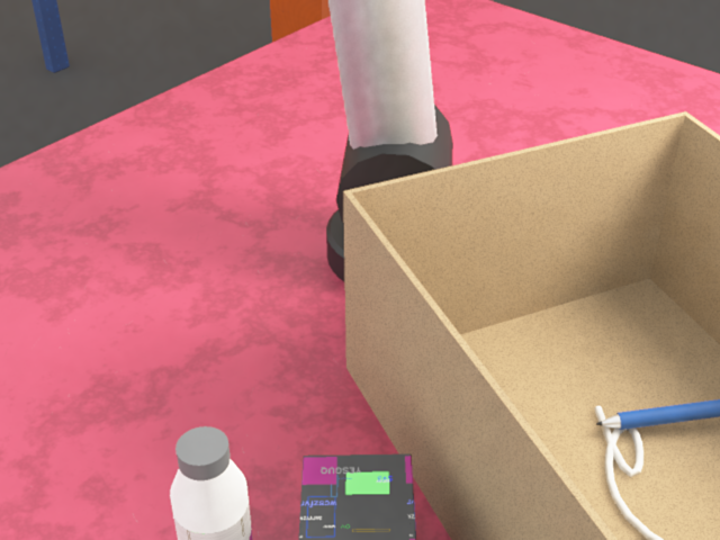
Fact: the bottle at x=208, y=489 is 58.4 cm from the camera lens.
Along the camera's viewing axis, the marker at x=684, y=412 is 74 cm out.
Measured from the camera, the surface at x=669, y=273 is 87.3 cm away.
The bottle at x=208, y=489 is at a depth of 58.4 cm.
